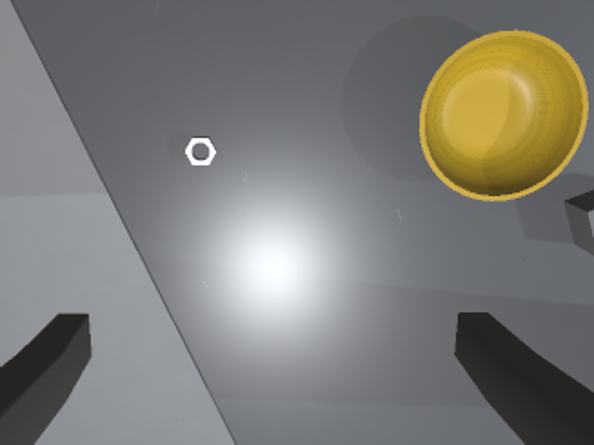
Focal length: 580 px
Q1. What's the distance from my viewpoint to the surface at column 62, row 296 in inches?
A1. 46.6 inches.

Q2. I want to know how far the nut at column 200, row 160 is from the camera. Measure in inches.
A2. 13.5 inches.

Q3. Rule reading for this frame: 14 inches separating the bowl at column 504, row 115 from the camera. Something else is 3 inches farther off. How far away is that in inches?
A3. 17 inches.

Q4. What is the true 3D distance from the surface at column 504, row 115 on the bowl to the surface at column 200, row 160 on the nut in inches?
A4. 7.2 inches.

